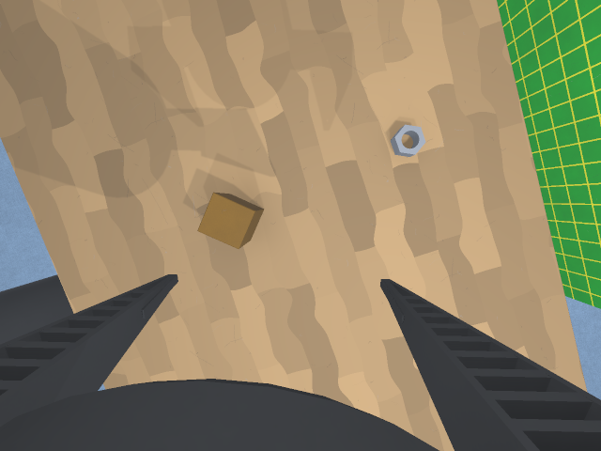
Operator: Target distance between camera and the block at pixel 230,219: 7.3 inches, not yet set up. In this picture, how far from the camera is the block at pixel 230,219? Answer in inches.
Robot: 8.4 inches.
